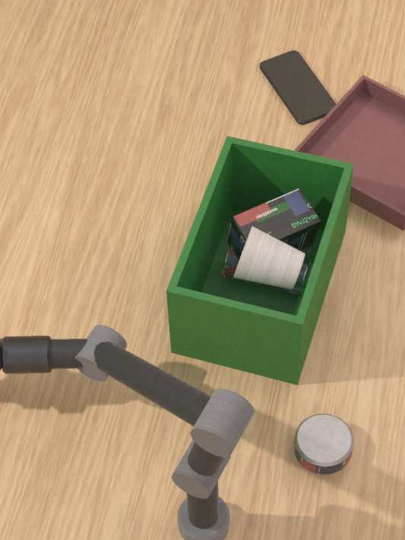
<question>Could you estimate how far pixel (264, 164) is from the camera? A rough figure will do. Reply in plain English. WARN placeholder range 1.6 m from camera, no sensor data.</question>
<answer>Roughly 2 m.</answer>
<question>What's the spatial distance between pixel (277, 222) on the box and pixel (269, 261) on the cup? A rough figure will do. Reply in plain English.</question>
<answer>Looks like 0.1 m.</answer>
